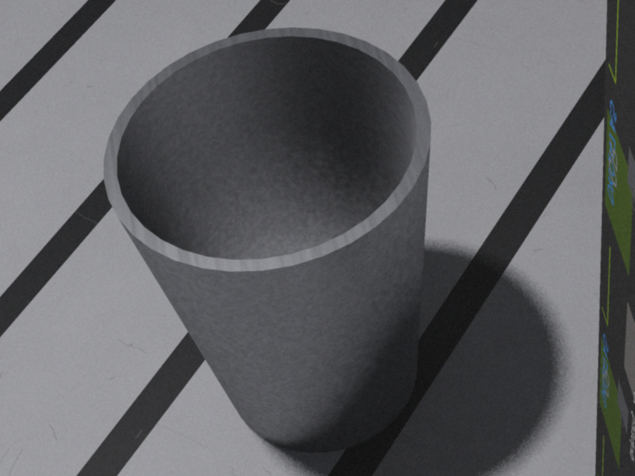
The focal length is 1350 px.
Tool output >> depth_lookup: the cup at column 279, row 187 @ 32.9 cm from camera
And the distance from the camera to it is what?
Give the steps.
Depth ≈ 32.9 cm (as stated)
So the depth is 32.9 cm.
